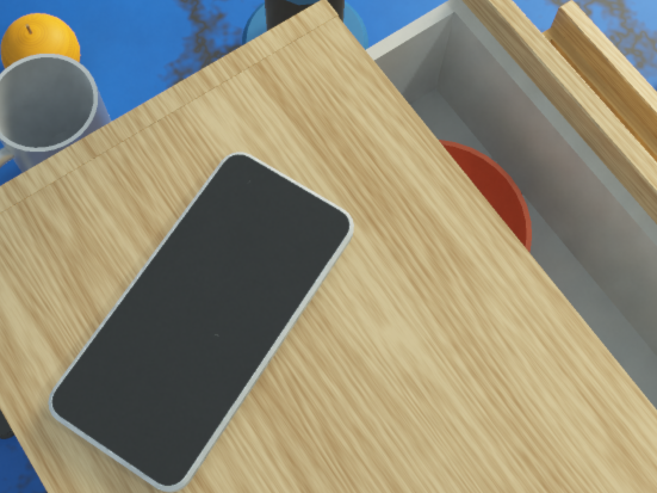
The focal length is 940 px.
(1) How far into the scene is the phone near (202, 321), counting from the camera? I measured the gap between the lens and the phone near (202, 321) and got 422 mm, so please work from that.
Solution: 422 mm.
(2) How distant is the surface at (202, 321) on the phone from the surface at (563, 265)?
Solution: 250 mm.
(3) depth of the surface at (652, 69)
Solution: 780 mm.
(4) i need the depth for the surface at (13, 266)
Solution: 438 mm.
